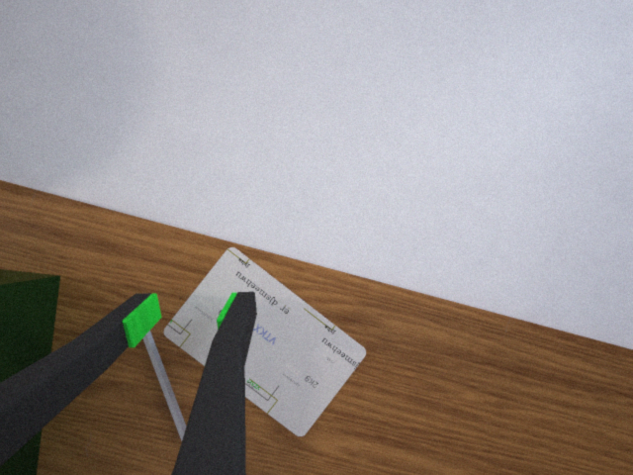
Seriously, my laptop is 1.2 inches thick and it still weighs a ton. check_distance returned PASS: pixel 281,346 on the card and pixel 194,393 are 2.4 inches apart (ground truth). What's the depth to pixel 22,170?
around 7.1 inches

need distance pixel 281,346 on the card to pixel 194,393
2.4 inches

